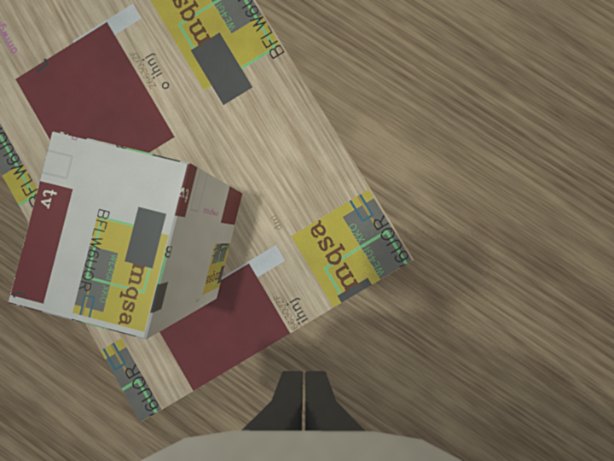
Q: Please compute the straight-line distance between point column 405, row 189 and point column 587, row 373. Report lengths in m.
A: 0.17 m.
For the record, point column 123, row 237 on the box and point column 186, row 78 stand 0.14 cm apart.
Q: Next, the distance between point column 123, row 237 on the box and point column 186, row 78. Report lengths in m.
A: That 0.14 cm doesn't fit this picture. I'd estimate 0.14 m.
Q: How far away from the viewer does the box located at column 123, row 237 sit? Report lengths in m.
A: 0.13 m.
